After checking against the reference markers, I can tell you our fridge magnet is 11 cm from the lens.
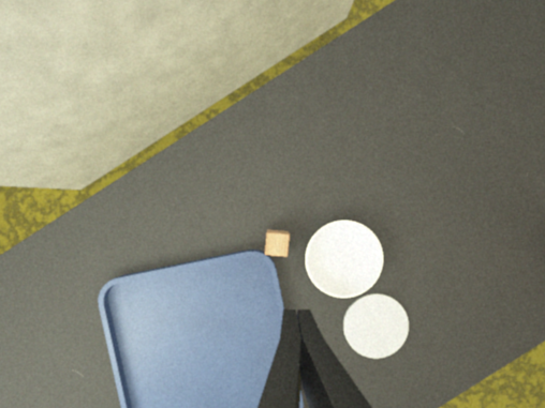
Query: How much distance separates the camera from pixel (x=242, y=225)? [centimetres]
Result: 37.4 centimetres
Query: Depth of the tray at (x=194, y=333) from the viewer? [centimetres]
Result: 37.4 centimetres
